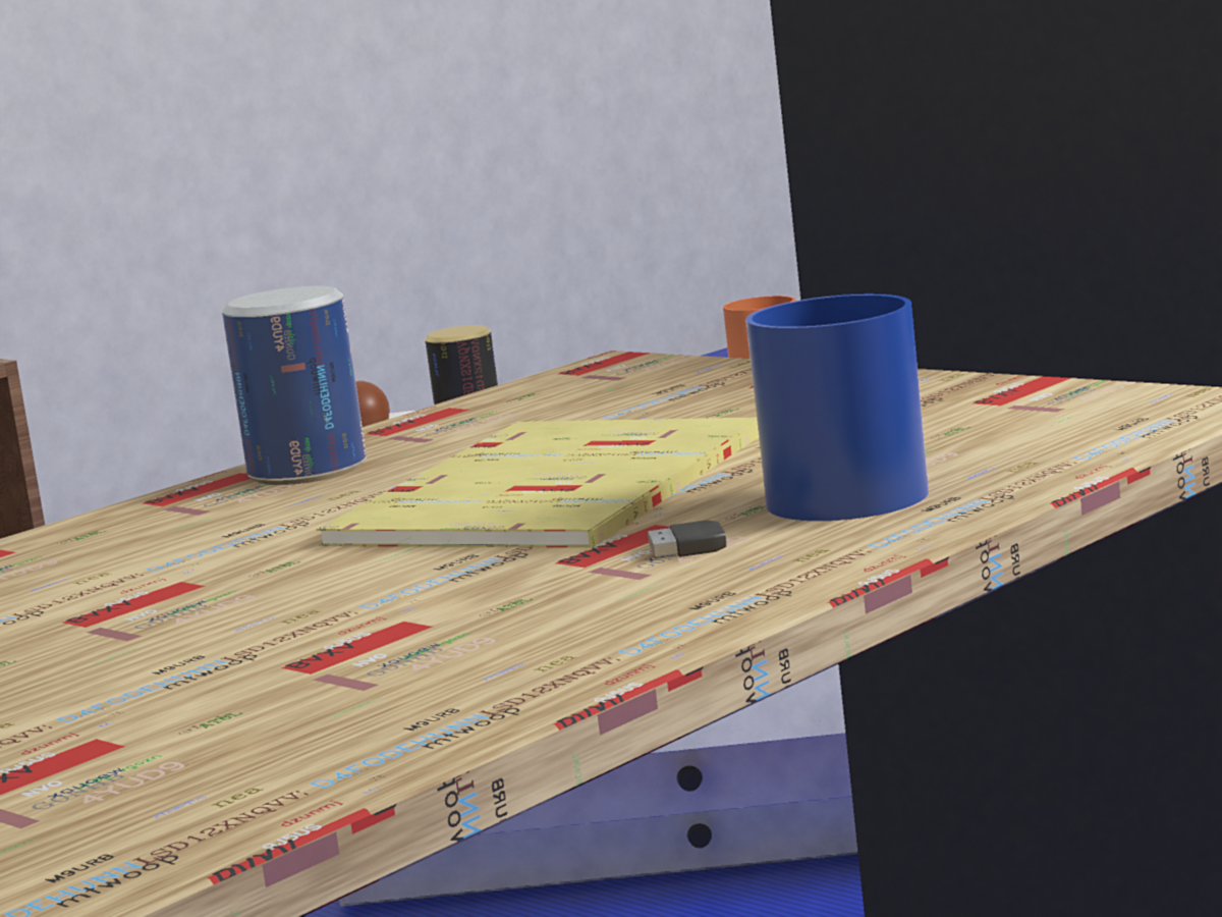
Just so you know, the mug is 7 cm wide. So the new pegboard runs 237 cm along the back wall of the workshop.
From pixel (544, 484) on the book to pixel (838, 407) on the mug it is 17 cm.
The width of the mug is 7 cm.
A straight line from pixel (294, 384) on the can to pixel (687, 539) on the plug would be 29 cm long.
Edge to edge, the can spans 6 cm.
